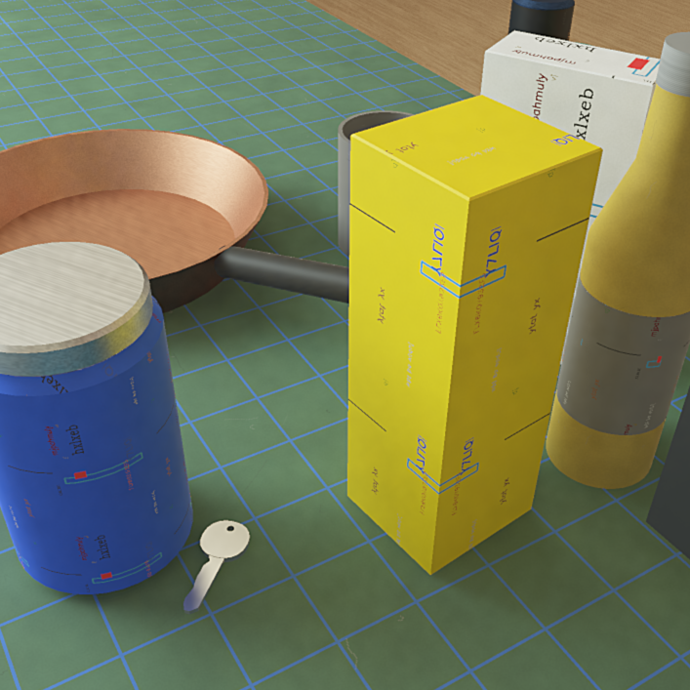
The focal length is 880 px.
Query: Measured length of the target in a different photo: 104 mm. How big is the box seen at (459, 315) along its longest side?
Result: about 217 mm
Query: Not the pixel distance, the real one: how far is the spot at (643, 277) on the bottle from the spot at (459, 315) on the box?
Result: about 112 mm
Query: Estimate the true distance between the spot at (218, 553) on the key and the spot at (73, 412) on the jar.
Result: about 125 mm
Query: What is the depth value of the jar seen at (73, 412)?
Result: about 347 mm
